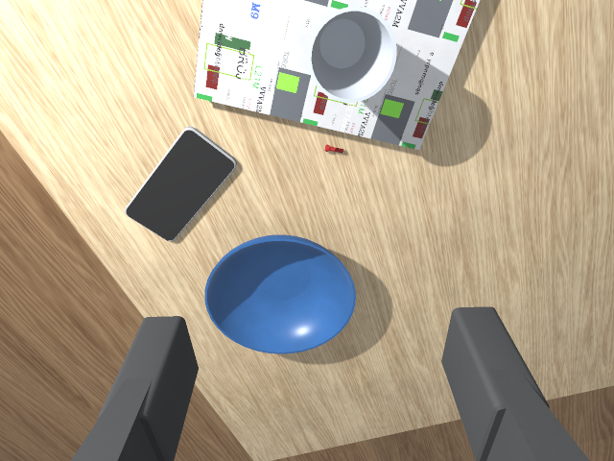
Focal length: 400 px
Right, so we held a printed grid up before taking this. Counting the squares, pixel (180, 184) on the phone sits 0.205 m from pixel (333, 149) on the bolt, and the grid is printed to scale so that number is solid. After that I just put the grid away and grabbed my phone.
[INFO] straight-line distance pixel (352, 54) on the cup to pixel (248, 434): 0.758 m.
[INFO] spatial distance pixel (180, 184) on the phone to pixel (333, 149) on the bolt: 0.205 m.
